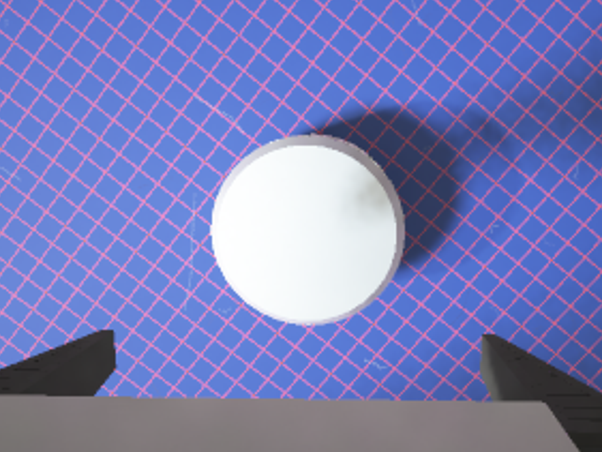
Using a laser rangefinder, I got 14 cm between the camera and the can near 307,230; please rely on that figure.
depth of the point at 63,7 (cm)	16
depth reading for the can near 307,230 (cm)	14
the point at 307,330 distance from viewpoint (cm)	18
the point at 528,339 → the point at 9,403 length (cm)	17
